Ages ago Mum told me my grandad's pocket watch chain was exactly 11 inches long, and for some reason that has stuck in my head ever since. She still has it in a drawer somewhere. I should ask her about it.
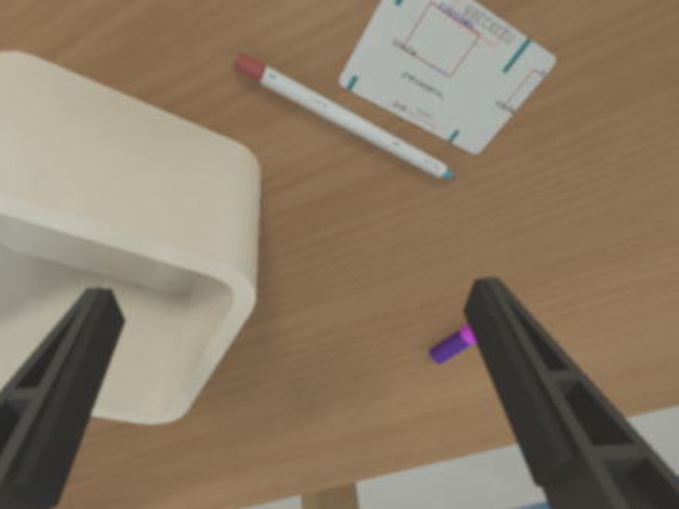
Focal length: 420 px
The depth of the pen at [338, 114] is 7.7 inches.
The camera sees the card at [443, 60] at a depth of 7.5 inches.
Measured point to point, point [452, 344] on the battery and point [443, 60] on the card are 8.3 inches apart.
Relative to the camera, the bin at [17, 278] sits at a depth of 8.6 inches.
